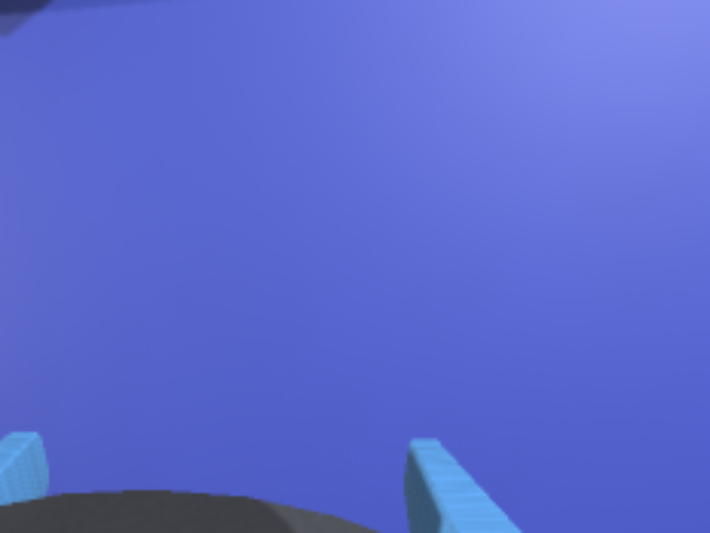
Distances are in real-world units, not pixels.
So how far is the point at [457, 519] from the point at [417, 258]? 135 mm
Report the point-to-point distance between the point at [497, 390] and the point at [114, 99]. 160 mm
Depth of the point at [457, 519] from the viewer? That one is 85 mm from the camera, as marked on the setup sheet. 85 mm
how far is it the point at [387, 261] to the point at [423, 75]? 59 mm
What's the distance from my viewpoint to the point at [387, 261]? 216 mm
